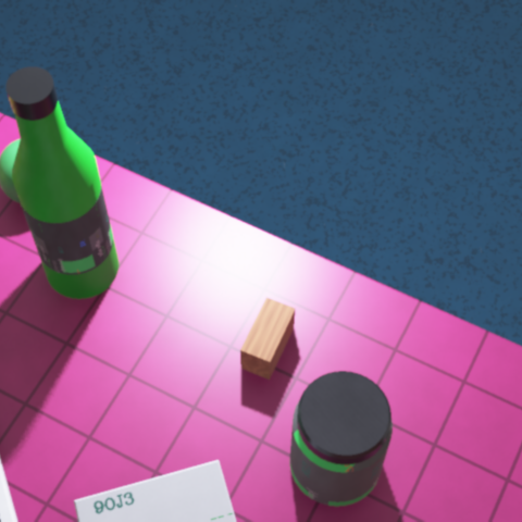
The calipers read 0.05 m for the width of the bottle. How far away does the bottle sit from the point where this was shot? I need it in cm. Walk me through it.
Real span = 5.0 cm (from the question)
Endpoints: (18, 195), (97, 169)
Span in the image = √((97 − 18)² + (195 − 169)²) = 83 px
Focal length ≈ 1050 px
Depth = focal length × real span ÷ span in the image = 1050 × 5.0 ÷ 83 = 63.3 cm
